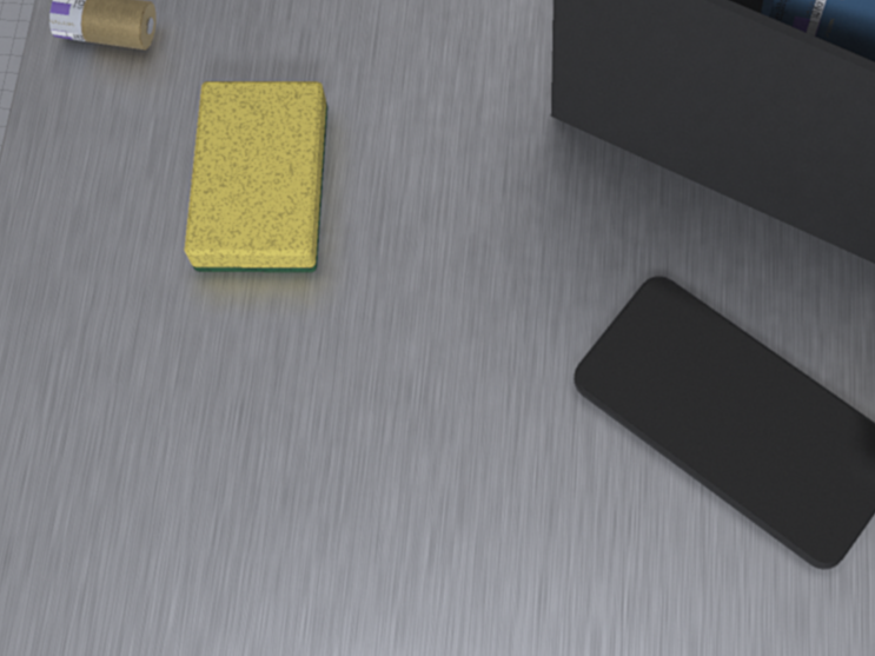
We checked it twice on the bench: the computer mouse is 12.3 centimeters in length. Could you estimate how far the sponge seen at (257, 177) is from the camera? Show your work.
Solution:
Actual size: about 9.9 cm
Edges: (250, 271), (262, 82)
Apparent size = sqrt((262 - 250)^2 + (271 - 82)^2) = 189 px
Focal length: about 1620 px
Depth = focal length * actual size / apparent size = 1620 * 9.9 / 189 = 84.9 cm
